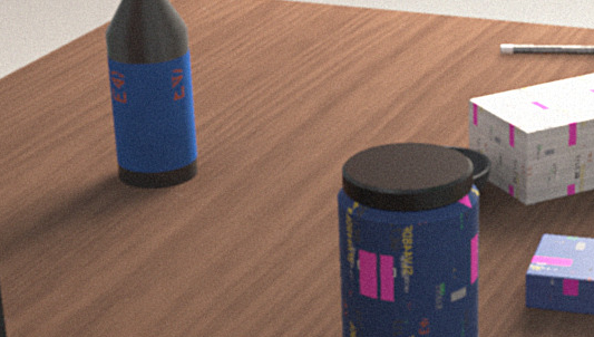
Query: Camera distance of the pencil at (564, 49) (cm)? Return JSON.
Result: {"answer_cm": 162}
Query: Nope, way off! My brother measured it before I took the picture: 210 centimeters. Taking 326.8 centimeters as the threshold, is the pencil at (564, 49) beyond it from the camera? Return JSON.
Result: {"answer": false}
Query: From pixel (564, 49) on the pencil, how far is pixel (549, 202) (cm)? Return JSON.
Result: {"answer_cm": 48.9}
